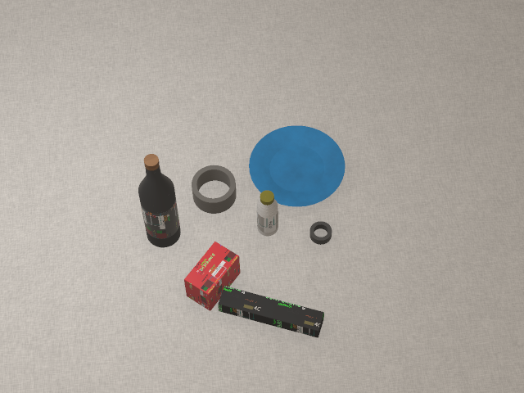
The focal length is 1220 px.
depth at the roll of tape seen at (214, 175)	2.78 m
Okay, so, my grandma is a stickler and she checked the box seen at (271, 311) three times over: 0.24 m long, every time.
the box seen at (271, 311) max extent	0.24 m
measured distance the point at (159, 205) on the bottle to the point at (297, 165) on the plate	0.44 m
